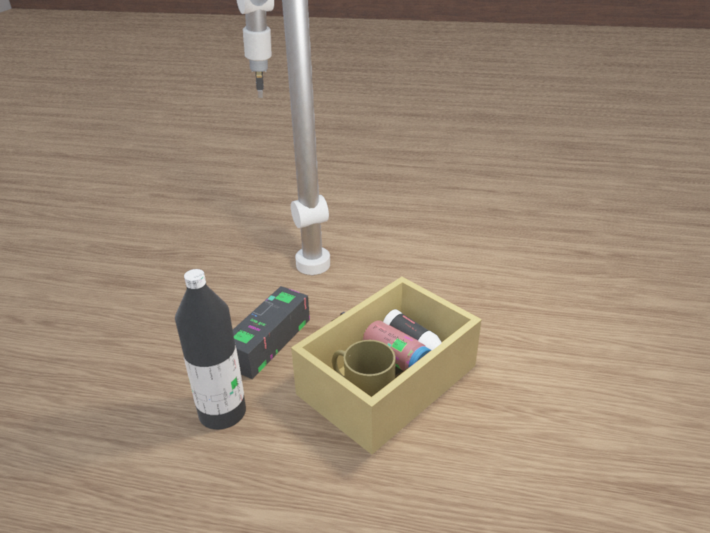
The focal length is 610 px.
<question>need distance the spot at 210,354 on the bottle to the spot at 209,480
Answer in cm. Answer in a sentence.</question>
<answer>The 3D distance between the spot at 210,354 on the bottle and the spot at 209,480 comes to 21 centimetres.</answer>
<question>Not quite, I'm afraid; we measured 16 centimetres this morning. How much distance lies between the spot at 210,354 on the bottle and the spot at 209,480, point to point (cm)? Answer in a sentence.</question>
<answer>A straight line from the spot at 210,354 on the bottle to the spot at 209,480 would be 16 centimetres long.</answer>
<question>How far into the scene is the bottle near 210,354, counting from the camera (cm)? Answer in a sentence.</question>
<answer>The camera sees the bottle near 210,354 at a depth of 75 centimetres.</answer>
